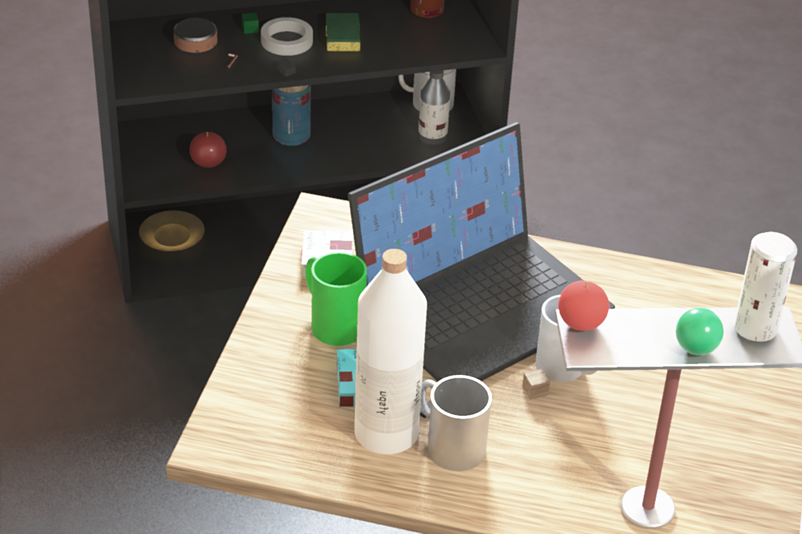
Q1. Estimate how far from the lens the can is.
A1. 1.99 metres.

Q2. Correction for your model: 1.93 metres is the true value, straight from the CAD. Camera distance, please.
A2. 1.93 metres.

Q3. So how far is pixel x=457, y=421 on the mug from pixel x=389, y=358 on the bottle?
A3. 0.12 metres.

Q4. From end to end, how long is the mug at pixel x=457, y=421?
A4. 0.12 metres.

